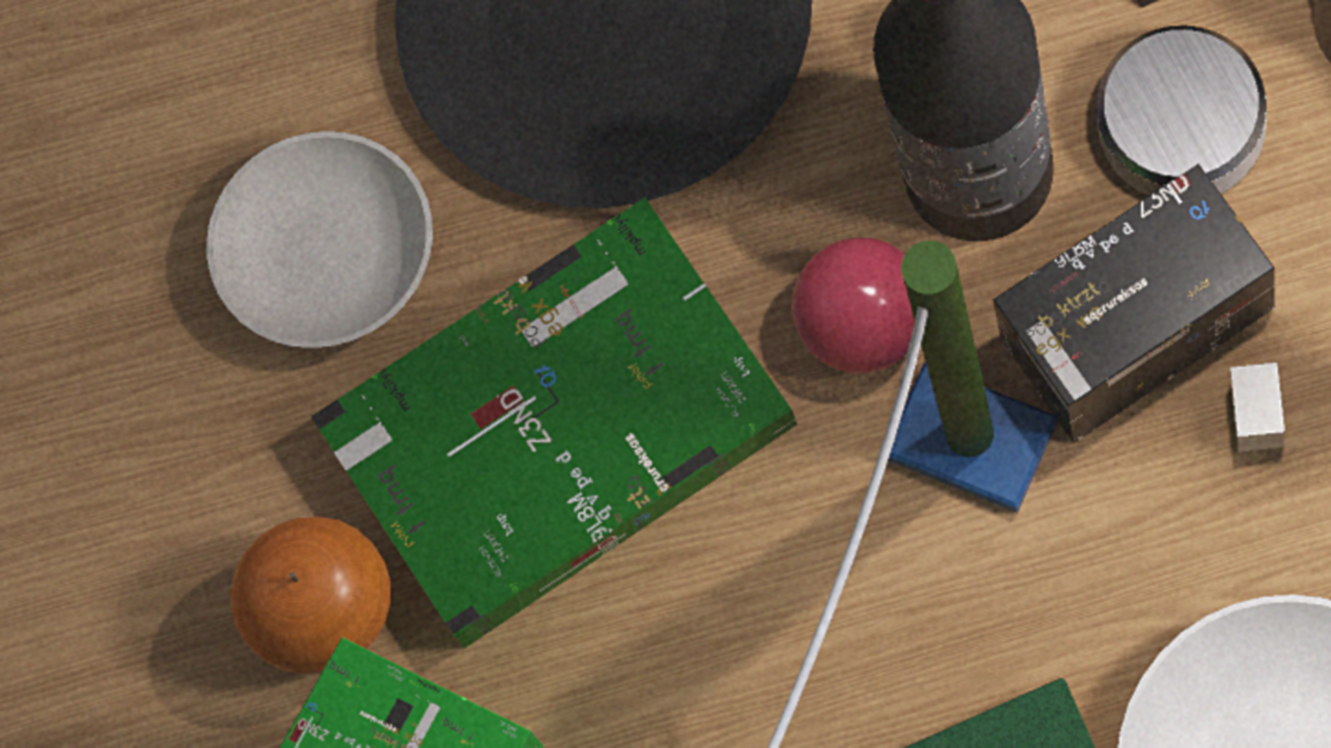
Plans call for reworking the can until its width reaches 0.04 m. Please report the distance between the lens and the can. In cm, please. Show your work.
Physical size: about 8.3 cm
Opposite edges: (1098, 110), (1265, 110)
Size in pixels = 1265 - 1098 = 167 px
Focal length: about 4370 px
Depth = focal length * physical size / size in pixels = 4370 * 8.3 / 167 = 217.2 cm
